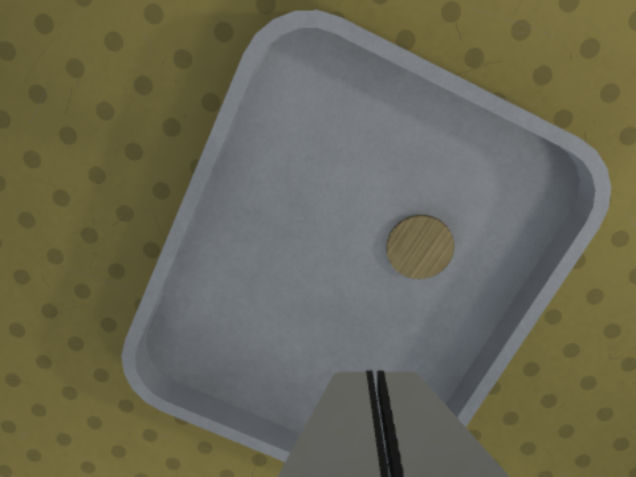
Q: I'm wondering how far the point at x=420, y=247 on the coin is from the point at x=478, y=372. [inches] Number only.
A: 1.8
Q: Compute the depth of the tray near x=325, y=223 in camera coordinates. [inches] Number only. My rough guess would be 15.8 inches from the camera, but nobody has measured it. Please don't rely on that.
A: 7.4
